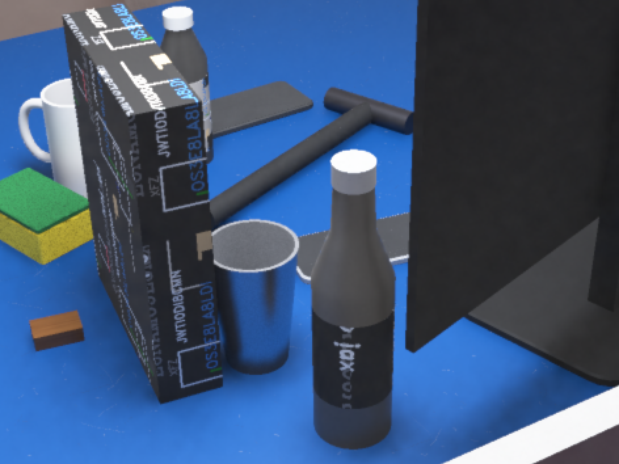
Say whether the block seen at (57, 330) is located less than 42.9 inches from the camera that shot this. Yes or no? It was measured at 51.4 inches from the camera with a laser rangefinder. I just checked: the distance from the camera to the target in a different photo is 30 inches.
no
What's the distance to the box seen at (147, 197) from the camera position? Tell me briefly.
It's 42.9 inches away.
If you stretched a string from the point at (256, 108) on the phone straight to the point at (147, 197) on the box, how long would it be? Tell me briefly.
It comes to 28 inches.
